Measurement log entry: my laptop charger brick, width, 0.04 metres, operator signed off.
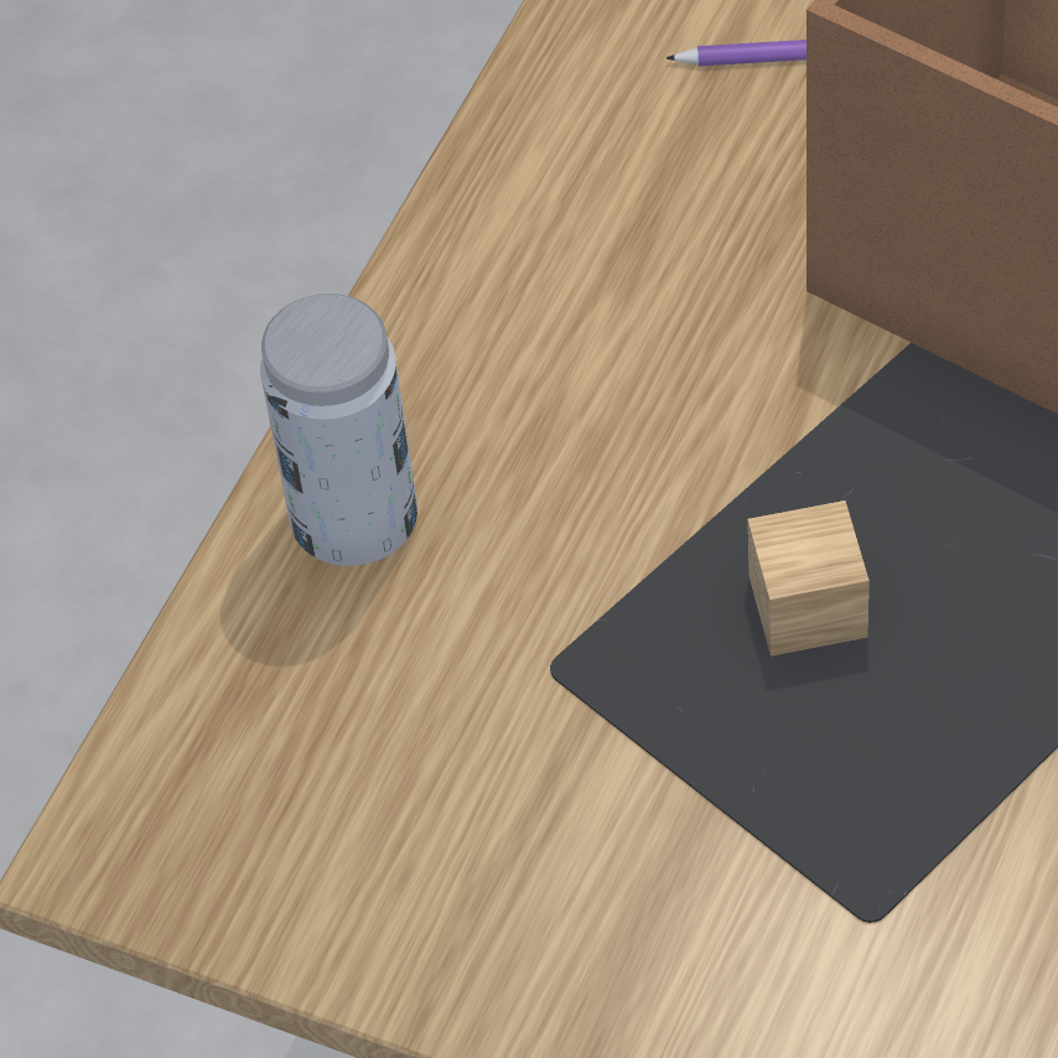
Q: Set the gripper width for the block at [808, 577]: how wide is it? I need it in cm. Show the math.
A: Distance: about 184.8 cm
Endpoints: (753, 588), (863, 567)
Apparent size = sqrt((863 - 753)^2 + (588 - 567)^2) = 112 px
Focal length: about 3720 px
Physical size = distance * apparent size / focal length = 184.8 * 112 / 3720 = 5.6 cm
